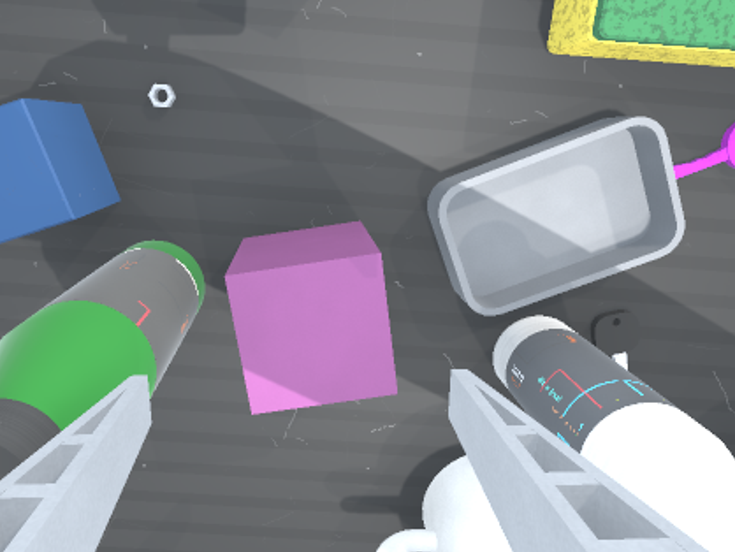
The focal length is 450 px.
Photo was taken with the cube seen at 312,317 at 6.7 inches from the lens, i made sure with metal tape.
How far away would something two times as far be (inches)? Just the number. 13.4
